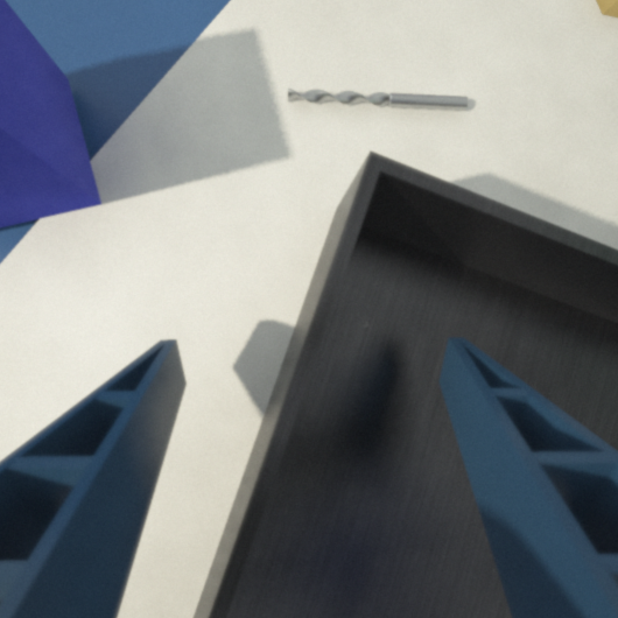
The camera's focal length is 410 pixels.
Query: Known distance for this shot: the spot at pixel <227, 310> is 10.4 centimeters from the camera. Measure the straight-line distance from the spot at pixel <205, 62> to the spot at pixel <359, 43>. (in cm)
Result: 4.2 centimeters
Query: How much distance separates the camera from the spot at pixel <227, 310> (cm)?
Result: 10.4 centimeters
